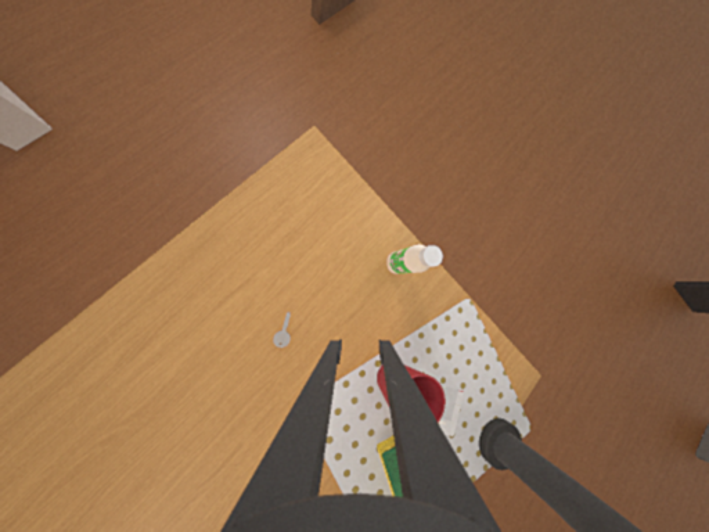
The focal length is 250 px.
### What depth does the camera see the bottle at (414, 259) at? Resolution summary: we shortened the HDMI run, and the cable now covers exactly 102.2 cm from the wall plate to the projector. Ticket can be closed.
That's 37.1 cm.

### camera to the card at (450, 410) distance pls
That's 47.7 cm.

